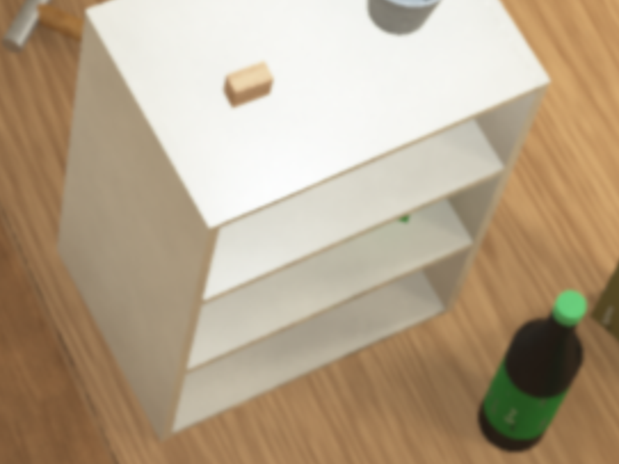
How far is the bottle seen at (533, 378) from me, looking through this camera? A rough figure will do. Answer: 2.9 m
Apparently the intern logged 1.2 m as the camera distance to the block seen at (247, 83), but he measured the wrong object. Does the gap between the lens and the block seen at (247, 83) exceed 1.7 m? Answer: yes
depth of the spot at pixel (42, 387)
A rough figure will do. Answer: 3.8 m
